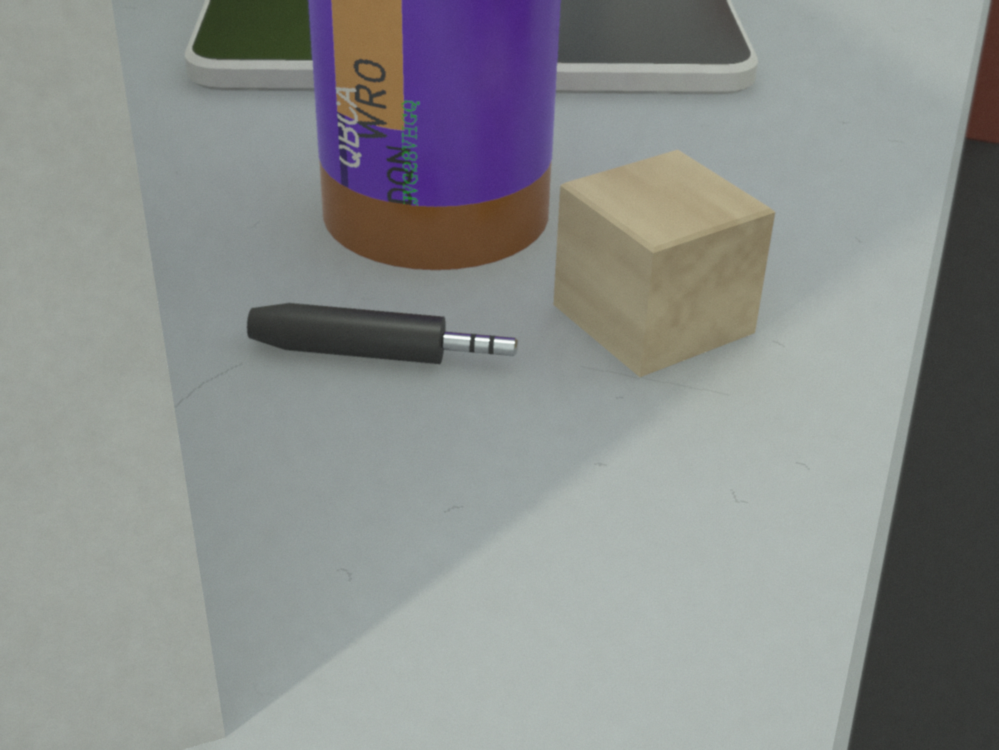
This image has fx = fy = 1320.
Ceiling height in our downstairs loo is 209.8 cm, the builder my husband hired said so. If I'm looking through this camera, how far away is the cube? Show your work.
True span ~ 3.9 cm
Edge pixels: (556, 257), (765, 269)
Span in pixels = sqrt((765 - 556)**2 + (269 - 257)**2) = 209 px
Depth = focal length * true span / span in pixels = 1320 * 3.9 / 209 = 24.6 cm
